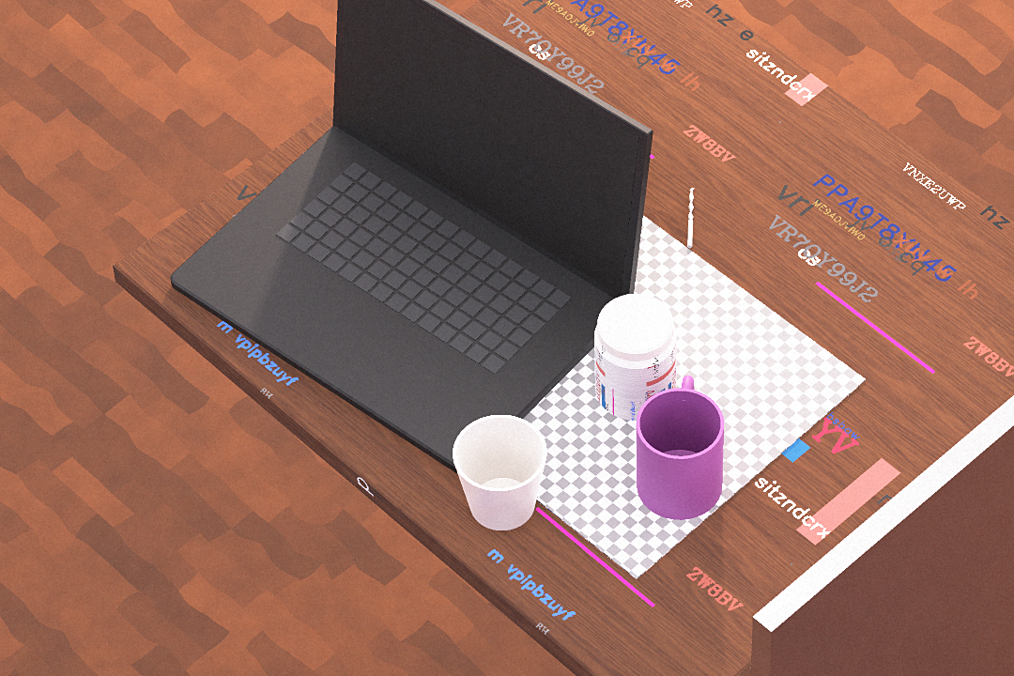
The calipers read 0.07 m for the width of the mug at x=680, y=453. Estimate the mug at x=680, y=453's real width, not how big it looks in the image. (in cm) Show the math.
True size ≈ 7.0 cm (from the question)
There's nothing to calculate: the width is 7.0 cm.
